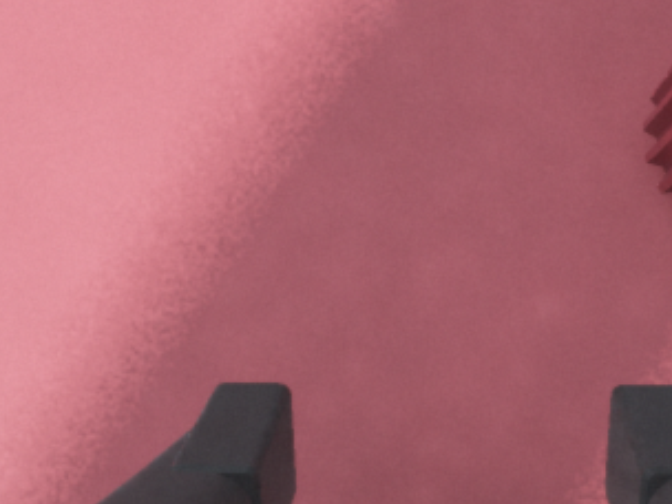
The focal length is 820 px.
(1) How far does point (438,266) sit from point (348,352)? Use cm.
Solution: 1.6 centimeters
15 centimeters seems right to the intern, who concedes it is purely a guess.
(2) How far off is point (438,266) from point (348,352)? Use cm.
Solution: 1.6 centimeters
